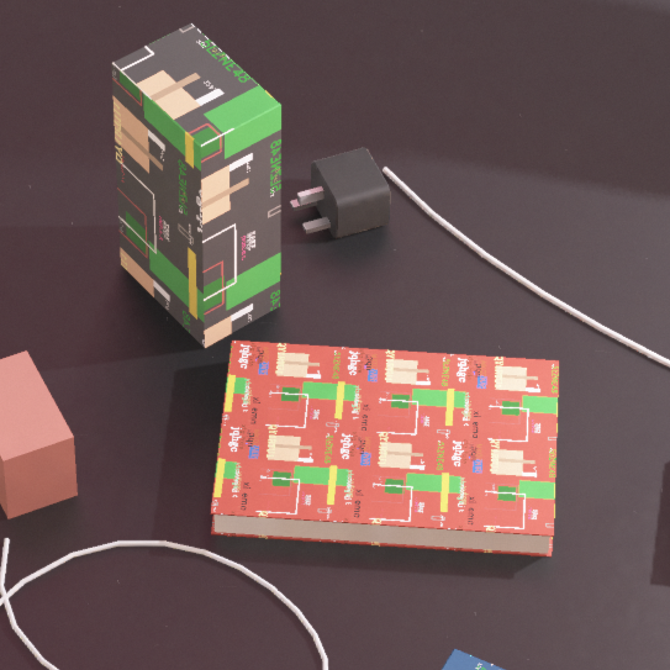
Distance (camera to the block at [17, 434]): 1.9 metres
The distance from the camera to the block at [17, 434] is 1.9 metres.
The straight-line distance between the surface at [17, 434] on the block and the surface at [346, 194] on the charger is 0.29 metres.
